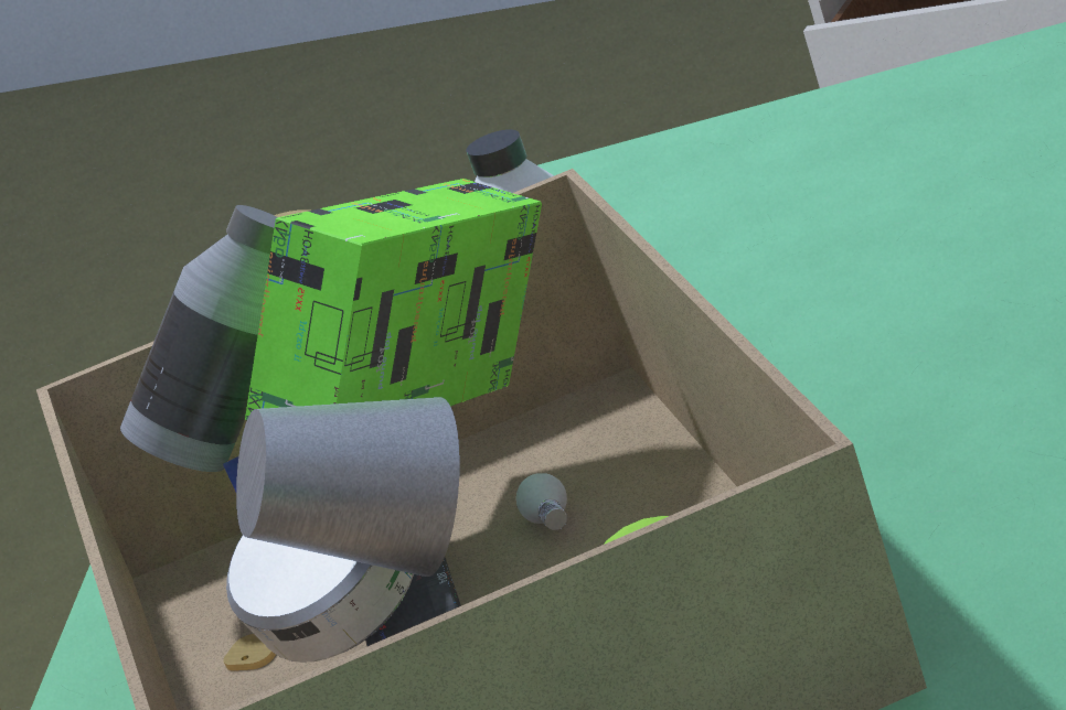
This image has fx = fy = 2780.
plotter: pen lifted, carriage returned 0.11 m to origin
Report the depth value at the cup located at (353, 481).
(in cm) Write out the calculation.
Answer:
Physical size ≈ 9.8 cm
Edge pixels: (236, 486), (458, 486)
Size in pixels = 458 - 236 = 222 px
Depth = focal length * physical size / size in pixels = 2780 * 9.8 / 222 = 122.7 cm
